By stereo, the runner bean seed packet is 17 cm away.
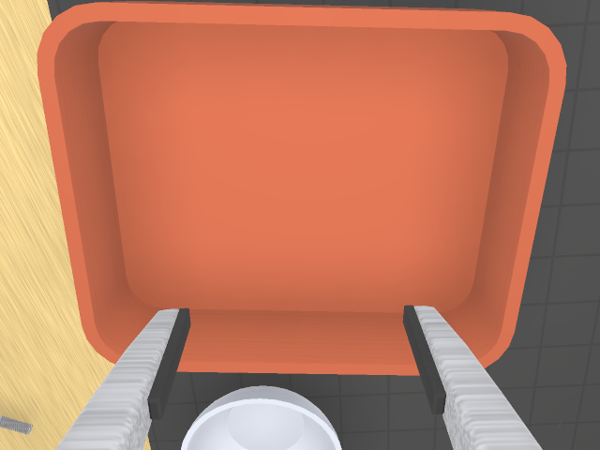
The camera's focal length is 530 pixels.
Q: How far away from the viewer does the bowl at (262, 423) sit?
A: Approx. 30.3 cm
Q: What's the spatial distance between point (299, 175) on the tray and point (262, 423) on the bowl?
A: Approx. 14.8 cm
